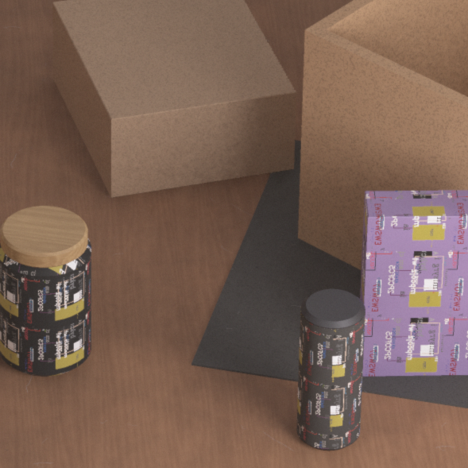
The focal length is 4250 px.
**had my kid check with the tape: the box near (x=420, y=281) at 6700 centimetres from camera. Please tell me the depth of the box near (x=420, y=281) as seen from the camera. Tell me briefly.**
That 6700 centimetres doesn't fit this picture. I'd estimate 357 centimetres.

